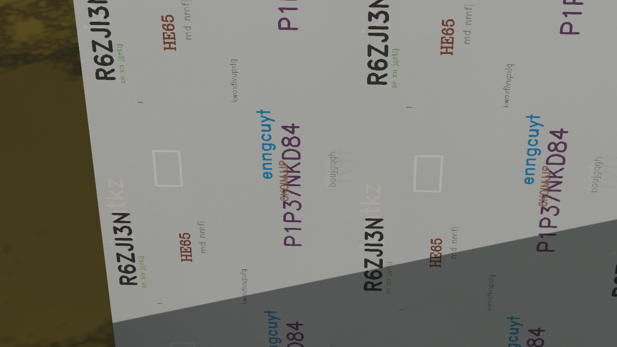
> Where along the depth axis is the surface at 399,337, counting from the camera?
Somewhere near 34 centimeters.
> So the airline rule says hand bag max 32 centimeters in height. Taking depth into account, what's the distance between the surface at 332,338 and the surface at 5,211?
About 28.4 centimeters, straight-line.
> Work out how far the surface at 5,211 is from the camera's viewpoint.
The surface at 5,211 sits about 59.3 centimeters away.
